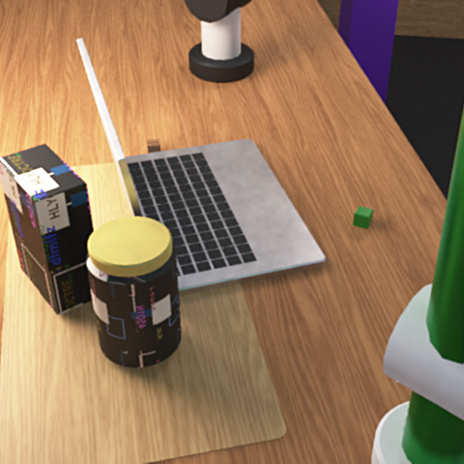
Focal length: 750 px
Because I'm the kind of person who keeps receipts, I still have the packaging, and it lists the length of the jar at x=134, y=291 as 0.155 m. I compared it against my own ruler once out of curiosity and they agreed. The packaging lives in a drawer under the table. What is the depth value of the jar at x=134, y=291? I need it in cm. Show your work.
True size ≈ 15.5 cm (your figure)
Endpoints: (125, 218), (146, 365)
Apparent size = sqrt((146 - 125)^2 + (365 - 218)^2) = 148 px
Depth = focal length * true size / apparent size = 750 * 15.5 / 148 = 78.5 cm
